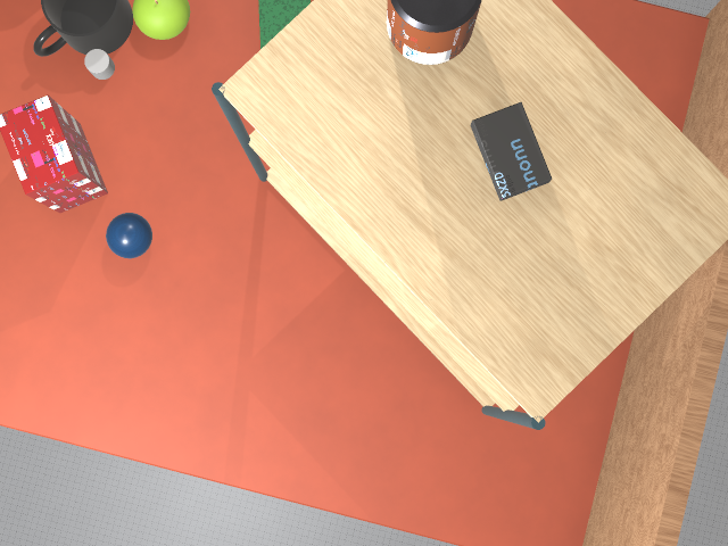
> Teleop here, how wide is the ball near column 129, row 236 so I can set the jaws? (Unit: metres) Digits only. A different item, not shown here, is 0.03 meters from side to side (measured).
0.05
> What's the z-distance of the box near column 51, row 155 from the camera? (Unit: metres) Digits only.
1.41
